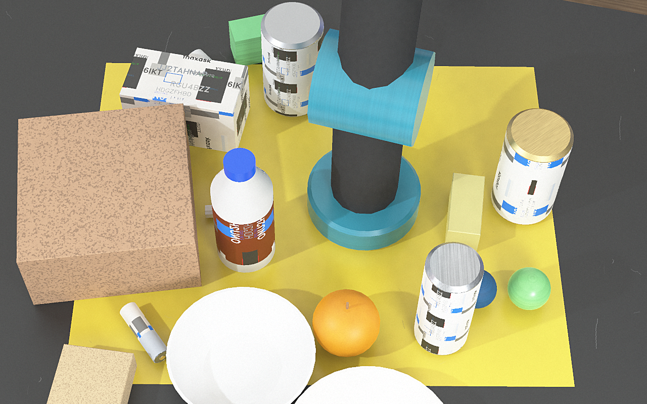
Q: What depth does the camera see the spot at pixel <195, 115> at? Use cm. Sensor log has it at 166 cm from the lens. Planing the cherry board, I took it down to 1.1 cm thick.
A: 166 centimeters
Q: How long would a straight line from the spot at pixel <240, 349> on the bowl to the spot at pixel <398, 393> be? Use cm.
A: ~21.7 centimeters
